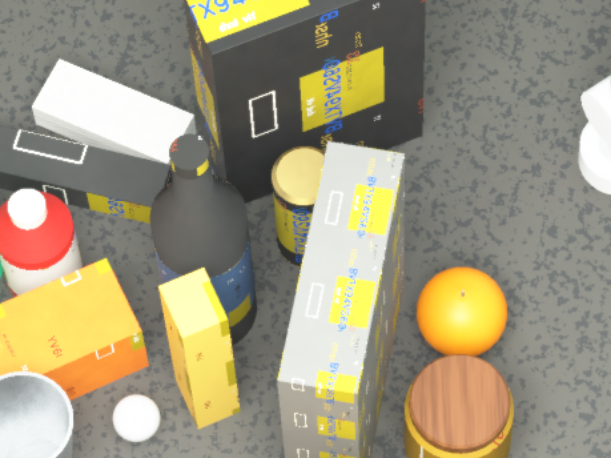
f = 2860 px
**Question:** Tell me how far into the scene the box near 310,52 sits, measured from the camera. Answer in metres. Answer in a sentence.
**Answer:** The range from the camera to the box near 310,52 is 2.26 m.

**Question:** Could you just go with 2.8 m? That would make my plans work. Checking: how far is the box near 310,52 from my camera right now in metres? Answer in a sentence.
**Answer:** The z-distance from the camera to the box near 310,52 is 2.26 m.

